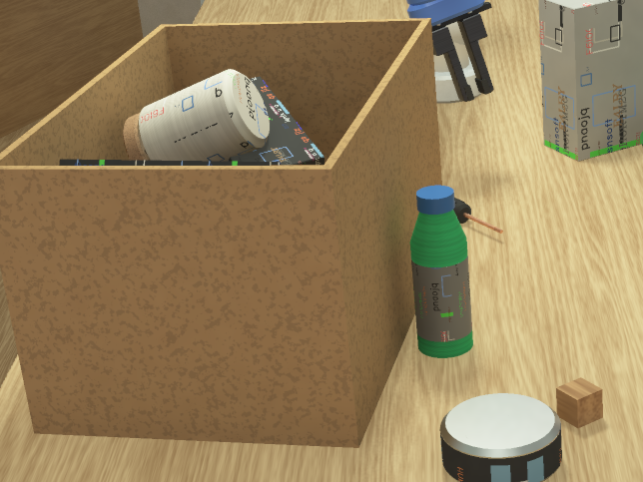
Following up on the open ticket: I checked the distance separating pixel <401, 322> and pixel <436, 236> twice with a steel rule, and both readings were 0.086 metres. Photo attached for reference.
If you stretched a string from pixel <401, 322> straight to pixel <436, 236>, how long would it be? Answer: 0.086 metres.
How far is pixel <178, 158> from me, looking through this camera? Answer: 1.067 metres.
